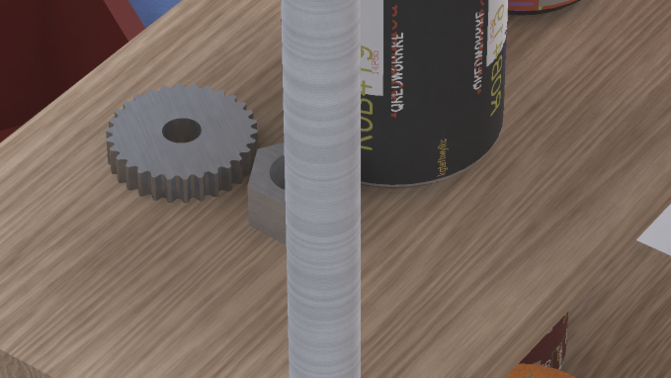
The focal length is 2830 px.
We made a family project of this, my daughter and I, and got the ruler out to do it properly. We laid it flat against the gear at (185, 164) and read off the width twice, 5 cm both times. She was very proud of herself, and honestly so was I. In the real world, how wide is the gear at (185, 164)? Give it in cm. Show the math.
True size ≈ 5.0 cm (from the question)
Answer: 5.0 cm
